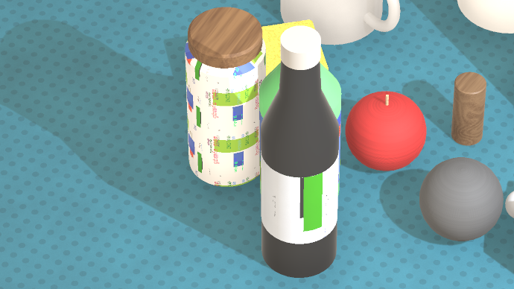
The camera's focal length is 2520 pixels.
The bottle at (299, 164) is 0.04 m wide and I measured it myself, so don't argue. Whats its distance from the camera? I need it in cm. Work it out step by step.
Actual span ≈ 4.0 cm, as given
Endpoints: (261, 151), (338, 151)
Apparent span = 338 - 261 = 77 px
Distance from the camera = focal length · actual span / apparent span = 2520 · 4.0 / 77 = 130.9 cm
